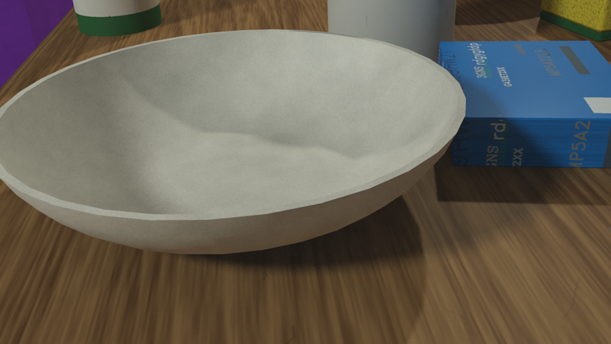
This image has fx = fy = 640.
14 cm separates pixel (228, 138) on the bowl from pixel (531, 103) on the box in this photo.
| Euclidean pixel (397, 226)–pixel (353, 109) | 8.3 cm. |
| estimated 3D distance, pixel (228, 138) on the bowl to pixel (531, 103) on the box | 14 cm. |
